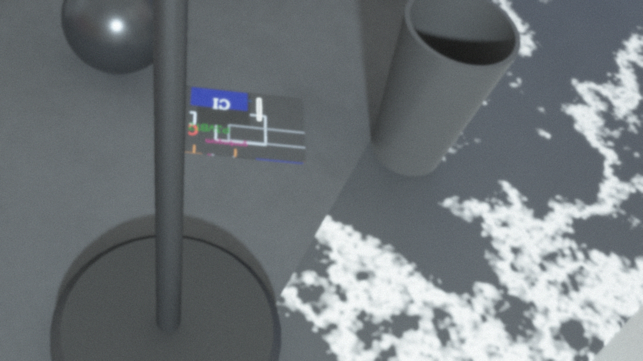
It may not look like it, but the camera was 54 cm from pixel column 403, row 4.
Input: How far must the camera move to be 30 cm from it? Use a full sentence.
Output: Going by the figure you gave, it's 24 cm.
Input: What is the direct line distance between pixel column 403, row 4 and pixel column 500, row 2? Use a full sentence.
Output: A string stretched from pixel column 403, row 4 to pixel column 500, row 2 would measure 7.5 cm.
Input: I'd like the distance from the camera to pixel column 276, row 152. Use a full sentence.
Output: Pixel column 276, row 152 has a depth from the camera of 43.7 cm.
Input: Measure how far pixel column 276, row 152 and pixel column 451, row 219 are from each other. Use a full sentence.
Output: The vector from pixel column 276, row 152 to pixel column 451, row 219 has a length of 10.2 cm.
